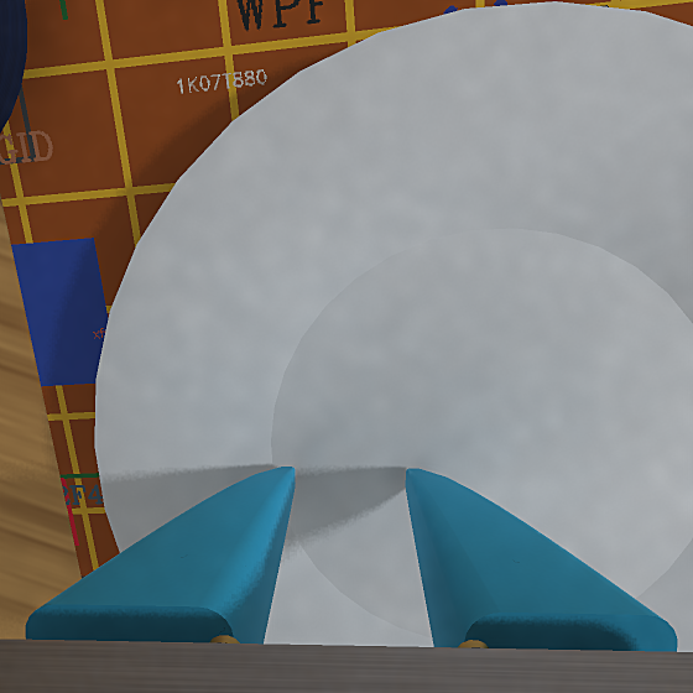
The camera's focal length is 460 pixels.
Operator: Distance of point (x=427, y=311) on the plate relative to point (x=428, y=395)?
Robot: 1 in
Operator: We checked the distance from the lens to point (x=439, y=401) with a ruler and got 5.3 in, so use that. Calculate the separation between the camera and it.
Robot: 5.3 in
